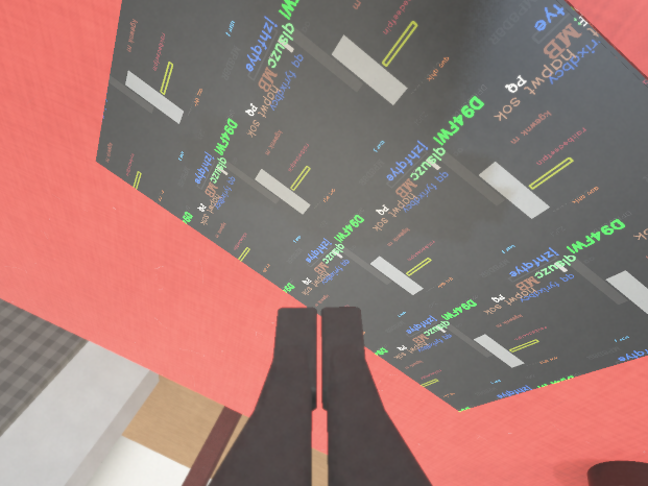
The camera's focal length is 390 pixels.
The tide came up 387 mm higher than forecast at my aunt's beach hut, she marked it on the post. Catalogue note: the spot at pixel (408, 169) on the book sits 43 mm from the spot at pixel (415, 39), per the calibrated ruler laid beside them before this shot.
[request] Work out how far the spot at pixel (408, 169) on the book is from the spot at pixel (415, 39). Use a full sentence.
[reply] The distance from the spot at pixel (408, 169) on the book to the spot at pixel (415, 39) is 43 mm.
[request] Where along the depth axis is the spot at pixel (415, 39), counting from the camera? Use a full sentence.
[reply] The distance between the lens and the spot at pixel (415, 39) is 115 mm.
